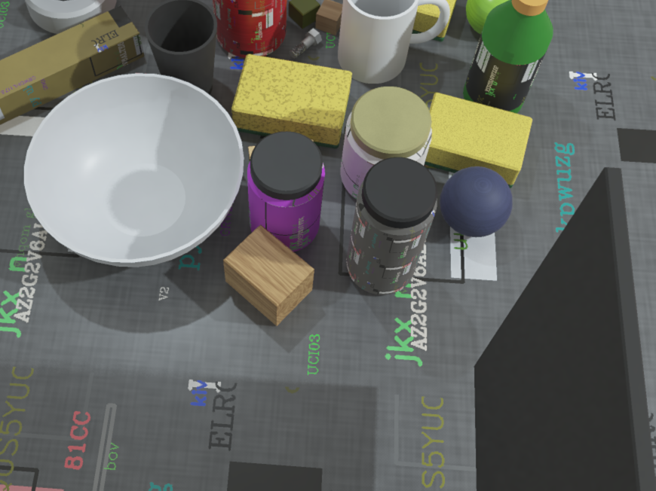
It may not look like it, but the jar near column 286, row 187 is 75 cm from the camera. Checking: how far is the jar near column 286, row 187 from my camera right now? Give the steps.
Depth = 75.0 cm, as given
No estimate is needed, so the answer is 75.0 cm.
